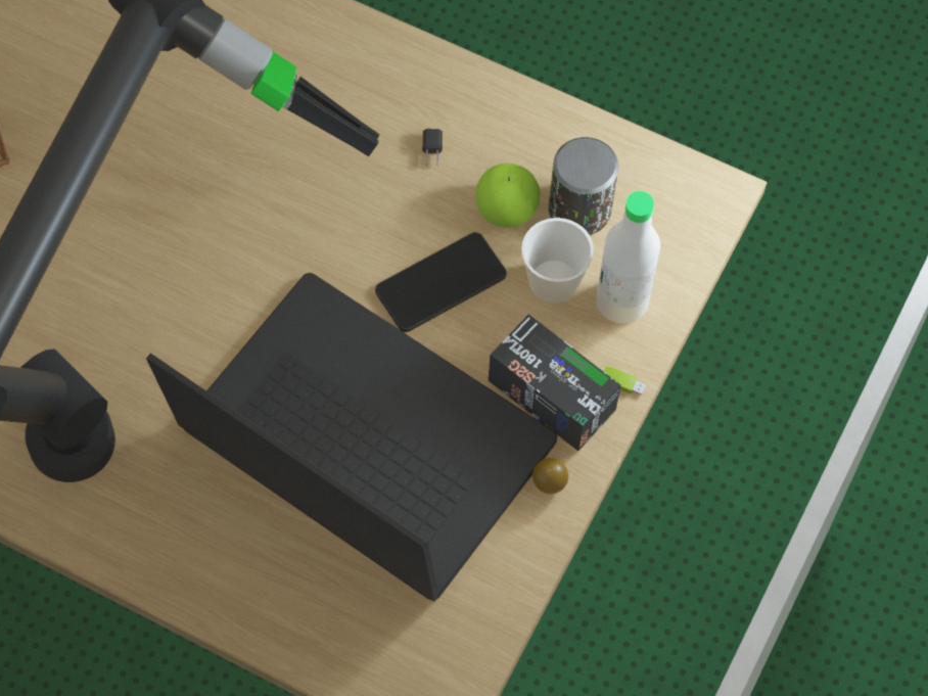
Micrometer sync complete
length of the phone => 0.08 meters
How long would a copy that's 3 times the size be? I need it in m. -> 0.24
